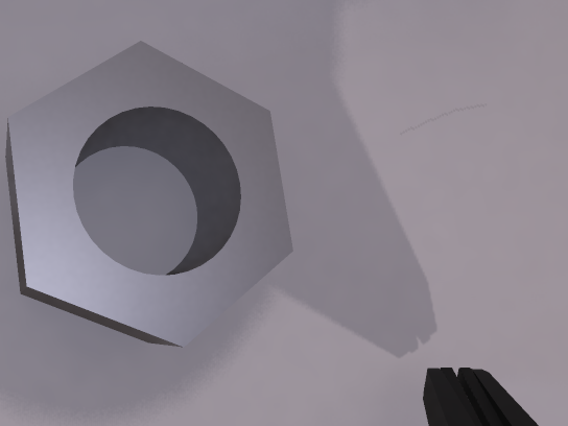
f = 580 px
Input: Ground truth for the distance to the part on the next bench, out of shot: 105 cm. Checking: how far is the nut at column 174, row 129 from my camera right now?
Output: About 7.6 cm
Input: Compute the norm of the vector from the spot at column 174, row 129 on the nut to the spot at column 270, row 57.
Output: About 2.9 cm
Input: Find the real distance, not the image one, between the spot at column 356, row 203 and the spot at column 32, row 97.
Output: About 5.4 cm
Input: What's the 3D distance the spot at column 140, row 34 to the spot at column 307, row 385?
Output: About 6 cm
